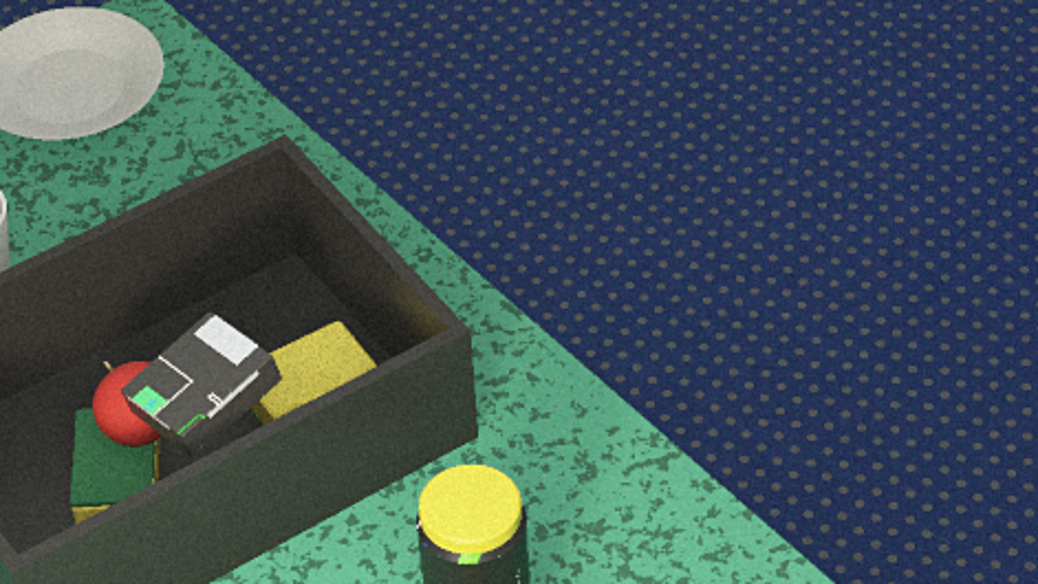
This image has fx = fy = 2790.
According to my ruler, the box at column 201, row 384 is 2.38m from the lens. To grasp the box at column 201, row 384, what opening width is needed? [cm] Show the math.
Distance from the camera = 238.0 cm (given)
Edges: (152, 428), (251, 340)
Apparent size = √((251 - 152)² + (428 - 340)²) = 132 px
Real size = distance from the camera · apparent size / focal length = 238.0 · 132 / 2790 = 11.3 cm
